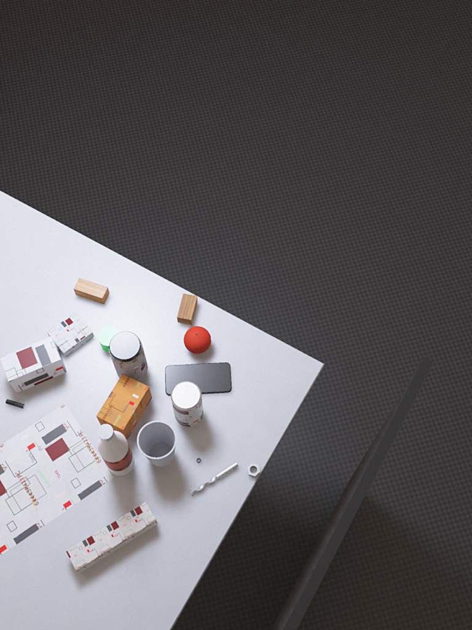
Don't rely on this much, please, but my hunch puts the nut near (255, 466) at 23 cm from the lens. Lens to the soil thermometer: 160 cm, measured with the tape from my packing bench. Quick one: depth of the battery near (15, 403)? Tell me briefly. Looks like 171 cm.
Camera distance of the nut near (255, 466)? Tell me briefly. Estimated at 165 cm.
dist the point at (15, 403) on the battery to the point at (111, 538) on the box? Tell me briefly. About 39 cm.
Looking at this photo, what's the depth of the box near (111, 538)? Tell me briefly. Around 156 cm.
